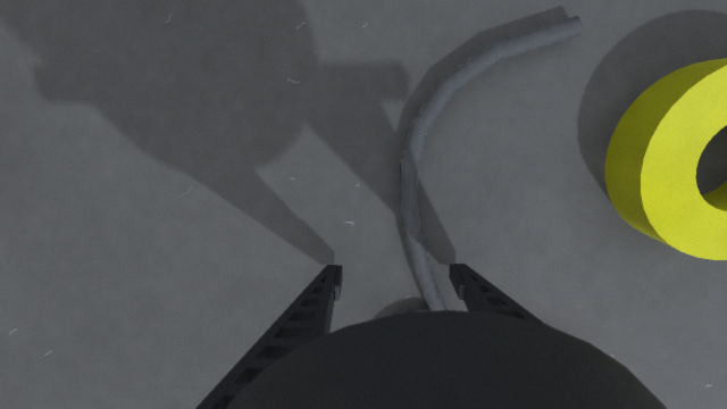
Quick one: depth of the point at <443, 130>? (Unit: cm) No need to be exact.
13 centimeters
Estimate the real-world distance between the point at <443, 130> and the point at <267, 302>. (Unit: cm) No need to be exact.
10 centimeters
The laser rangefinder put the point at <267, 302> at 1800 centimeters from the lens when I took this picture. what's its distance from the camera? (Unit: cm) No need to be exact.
I think there's been a mix-up: it looks like 16 centimeters, not 1800 centimeters.
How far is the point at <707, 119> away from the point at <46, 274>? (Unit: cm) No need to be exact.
25 centimeters
